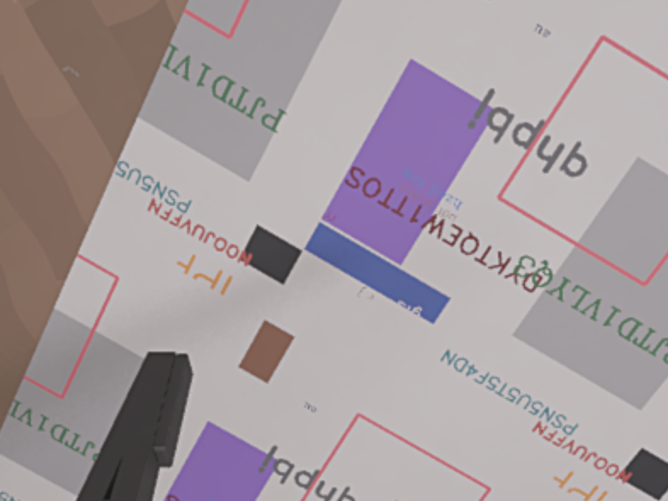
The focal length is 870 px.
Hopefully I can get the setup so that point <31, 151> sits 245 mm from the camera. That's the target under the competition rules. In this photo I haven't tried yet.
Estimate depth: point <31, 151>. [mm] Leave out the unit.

216

